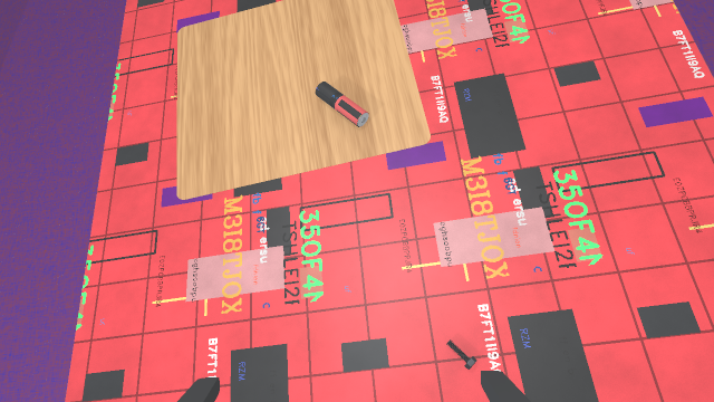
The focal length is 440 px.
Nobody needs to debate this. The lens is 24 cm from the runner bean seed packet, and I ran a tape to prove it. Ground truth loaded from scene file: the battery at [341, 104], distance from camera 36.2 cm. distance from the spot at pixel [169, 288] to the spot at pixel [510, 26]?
35.5 cm
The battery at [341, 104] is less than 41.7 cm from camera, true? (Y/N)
Y
